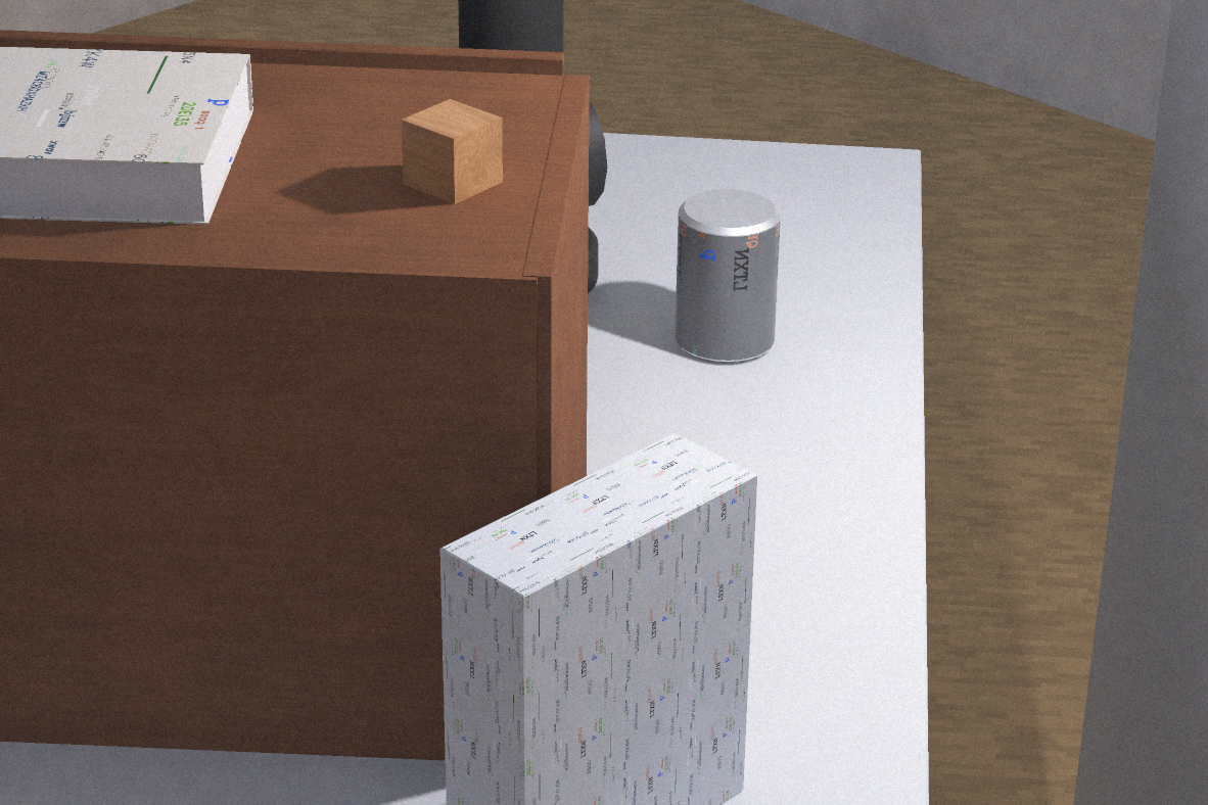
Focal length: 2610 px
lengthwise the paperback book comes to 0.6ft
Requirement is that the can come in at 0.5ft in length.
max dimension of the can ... 0.4ft
